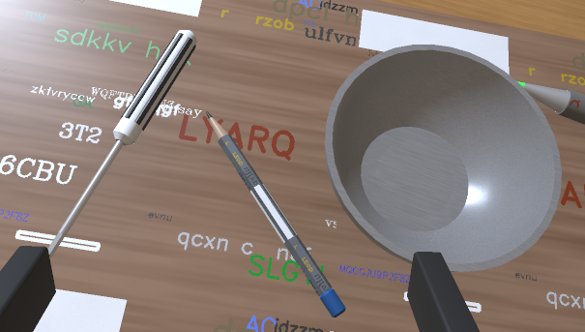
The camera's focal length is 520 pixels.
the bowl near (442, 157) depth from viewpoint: 256 mm
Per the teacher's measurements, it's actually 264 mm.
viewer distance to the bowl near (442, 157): 264 mm
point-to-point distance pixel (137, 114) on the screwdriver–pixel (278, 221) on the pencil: 83 mm
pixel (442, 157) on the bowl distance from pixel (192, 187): 125 mm
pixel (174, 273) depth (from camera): 232 mm
